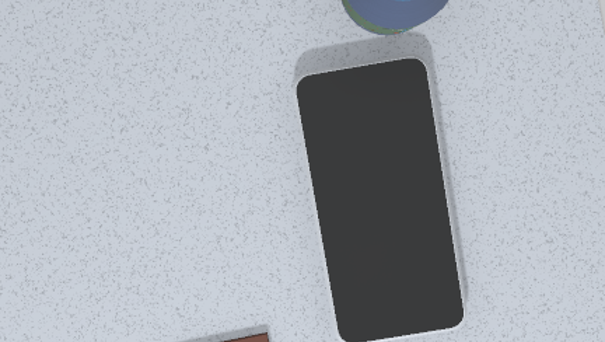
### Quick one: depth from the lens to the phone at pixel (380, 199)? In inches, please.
About 15.1 in

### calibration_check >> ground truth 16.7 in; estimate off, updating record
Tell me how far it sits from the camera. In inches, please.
16.7 in

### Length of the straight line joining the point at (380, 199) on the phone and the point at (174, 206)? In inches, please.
About 4.6 in

